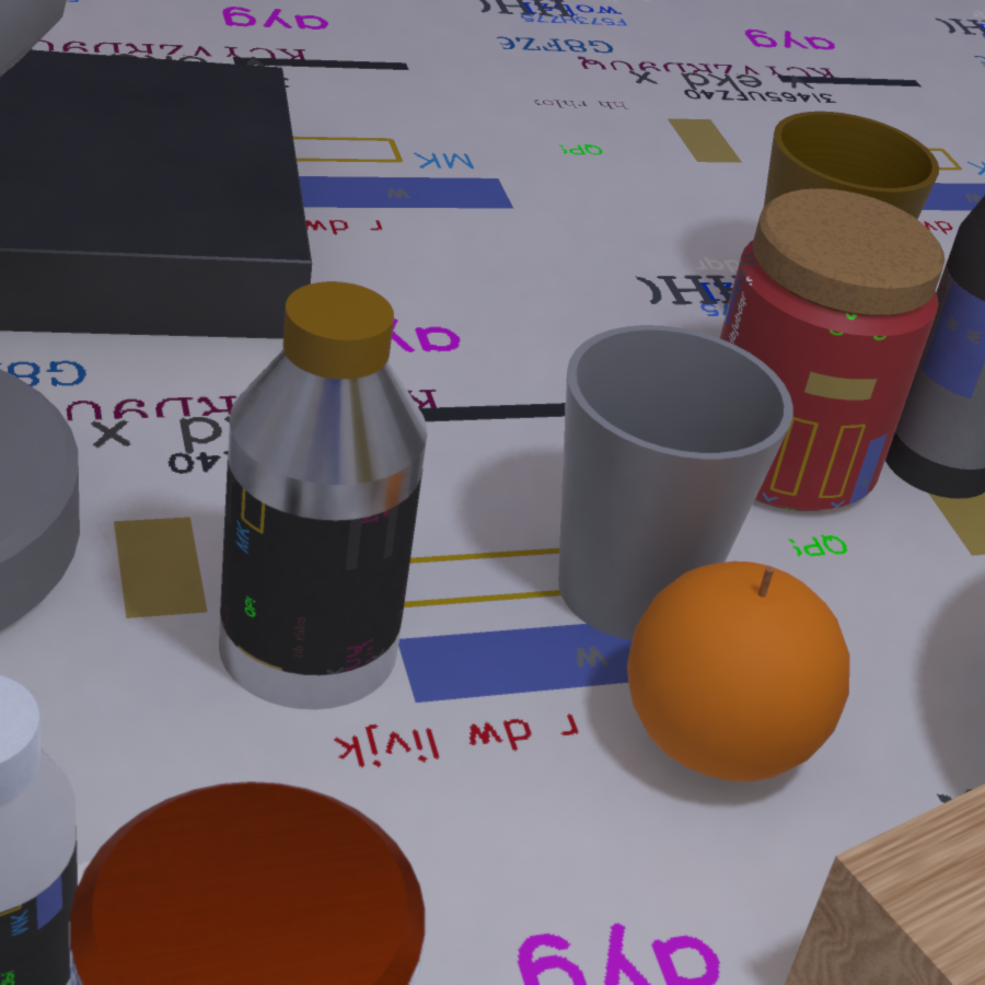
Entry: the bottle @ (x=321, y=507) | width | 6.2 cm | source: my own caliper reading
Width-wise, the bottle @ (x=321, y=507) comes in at 6.2 cm.
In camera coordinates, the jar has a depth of 65.8 cm.
